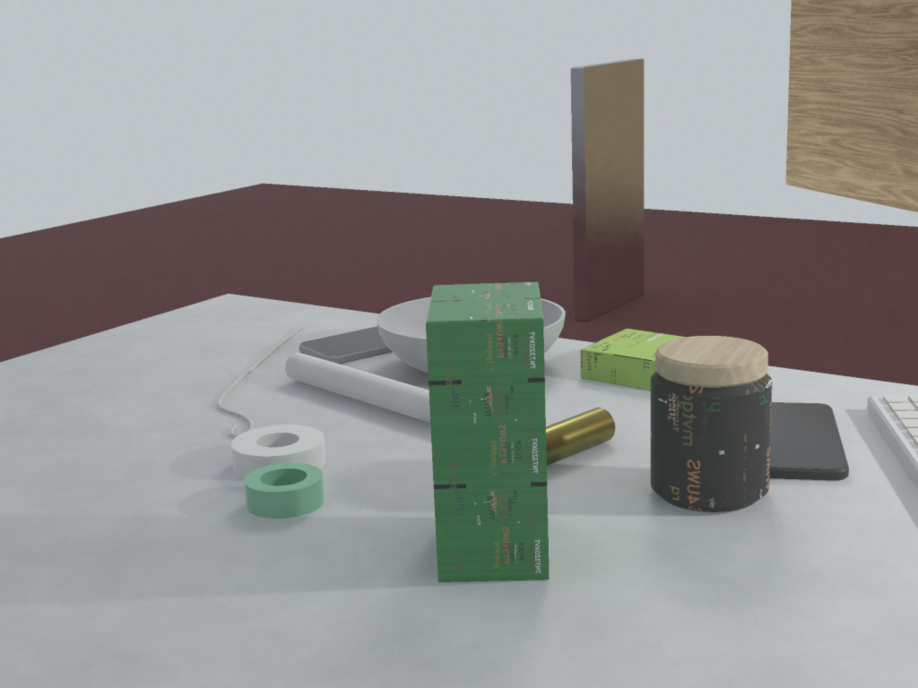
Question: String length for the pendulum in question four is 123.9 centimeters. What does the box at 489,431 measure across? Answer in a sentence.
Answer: In reality, the box at 489,431 is 6.4 centimeters wide.

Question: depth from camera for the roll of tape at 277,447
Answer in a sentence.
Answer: Relative to the camera, the roll of tape at 277,447 sits at a depth of 91.2 centimeters.

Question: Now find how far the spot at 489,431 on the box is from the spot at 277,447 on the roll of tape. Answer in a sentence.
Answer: The straight-line distance between the spot at 277,447 on the roll of tape and the spot at 489,431 on the box is 25.3 centimeters.

